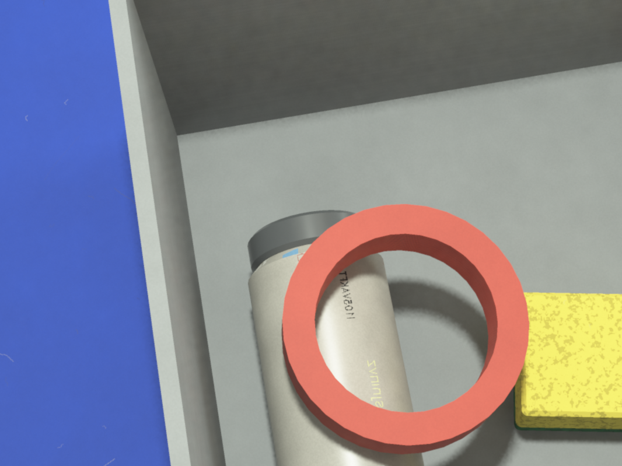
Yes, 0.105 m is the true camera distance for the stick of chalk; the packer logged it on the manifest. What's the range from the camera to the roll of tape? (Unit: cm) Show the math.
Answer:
Real size ≈ 10.2 cm
Edge pixels: (313, 242), (491, 413)
Apparent size = sqrt((491 - 313)^2 + (413 - 242)^2) = 247 px
Focal length ≈ 1330 px
Depth = focal length * real size / apparent size = 1330 * 10.2 / 247 = 54.9 cm
